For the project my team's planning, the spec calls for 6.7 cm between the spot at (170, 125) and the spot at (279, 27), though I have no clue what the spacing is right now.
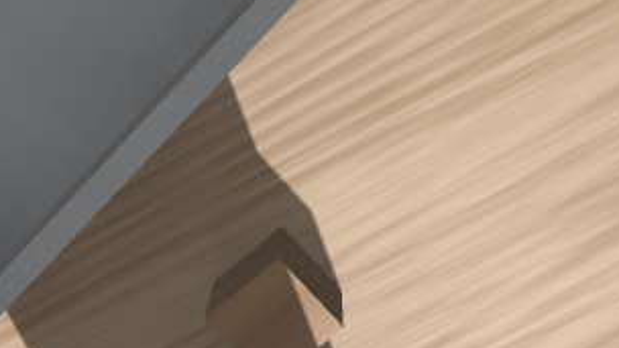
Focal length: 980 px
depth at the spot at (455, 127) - 25.7 cm.
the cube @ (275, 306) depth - 24.4 cm.
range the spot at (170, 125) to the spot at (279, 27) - 8.2 cm.
